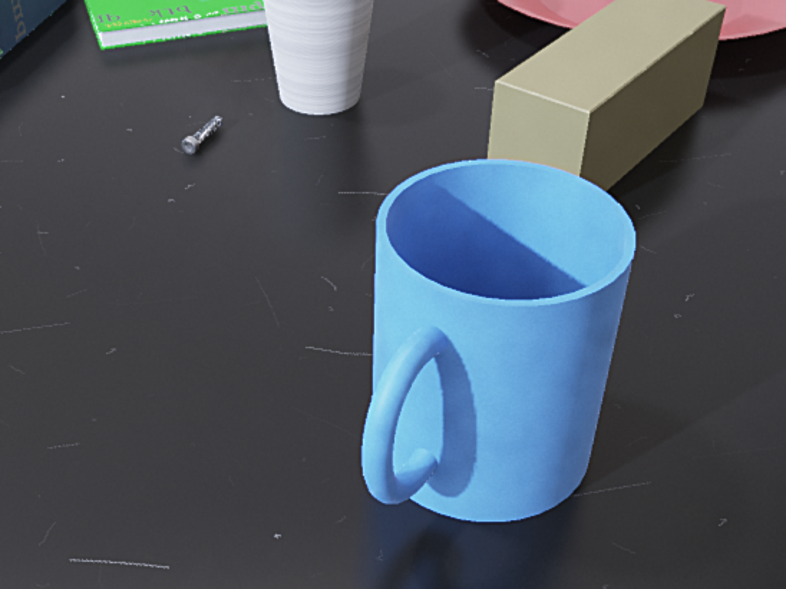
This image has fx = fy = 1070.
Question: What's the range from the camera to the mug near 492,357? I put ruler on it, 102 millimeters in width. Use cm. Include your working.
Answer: Actual span = 10.2 cm (as stated)
Endpoints: (375, 315), (608, 365)
Apparent span = √((608 − 375)² + (365 − 315)²) = 238 px
Depth = focal length × actual span / apparent span = 1070 × 10.2 / 238 = 45.9 cm
